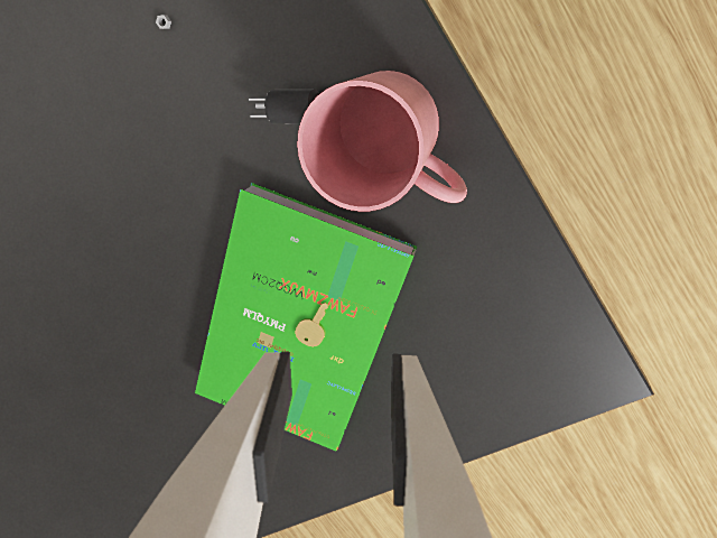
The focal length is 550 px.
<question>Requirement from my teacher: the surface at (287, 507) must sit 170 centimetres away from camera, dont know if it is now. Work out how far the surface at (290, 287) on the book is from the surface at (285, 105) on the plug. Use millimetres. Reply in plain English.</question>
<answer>roughly 157 millimetres</answer>
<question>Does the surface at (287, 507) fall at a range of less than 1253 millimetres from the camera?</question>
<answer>yep</answer>
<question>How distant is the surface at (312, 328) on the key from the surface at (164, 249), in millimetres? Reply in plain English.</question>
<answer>Close to 166 millimetres.</answer>
